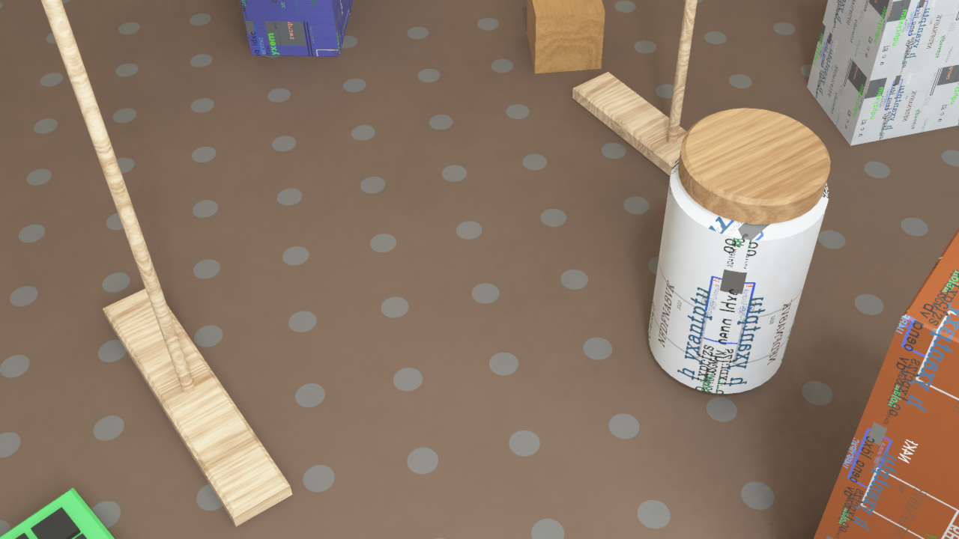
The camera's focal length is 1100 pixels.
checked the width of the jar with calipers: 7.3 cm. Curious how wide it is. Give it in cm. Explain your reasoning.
Physical size = 7.3 cm (given)
So the width is 7.3 cm.
